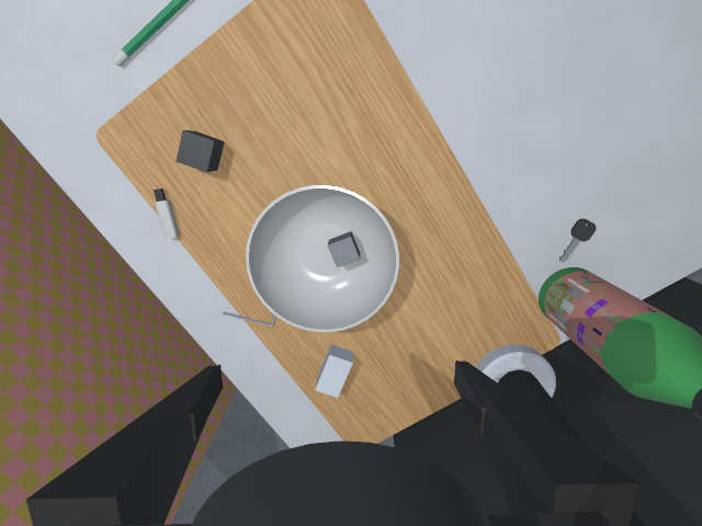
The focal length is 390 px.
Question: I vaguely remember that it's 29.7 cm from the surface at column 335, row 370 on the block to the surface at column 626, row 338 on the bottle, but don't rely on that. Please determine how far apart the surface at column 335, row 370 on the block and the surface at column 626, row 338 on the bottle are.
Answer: 27.6 cm

